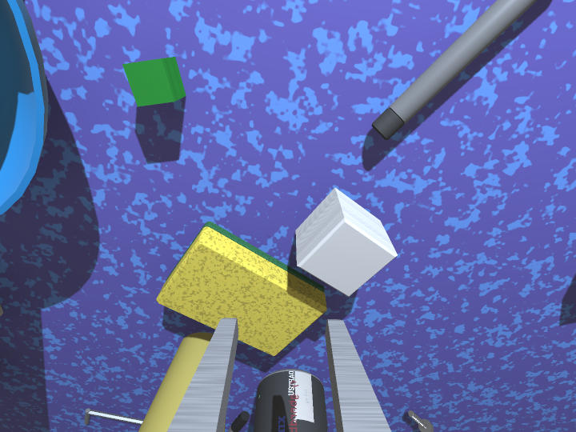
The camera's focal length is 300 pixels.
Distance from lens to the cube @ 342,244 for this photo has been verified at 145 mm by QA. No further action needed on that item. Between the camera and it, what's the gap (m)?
0.145 metres

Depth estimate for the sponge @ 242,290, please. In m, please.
~0.18 metres

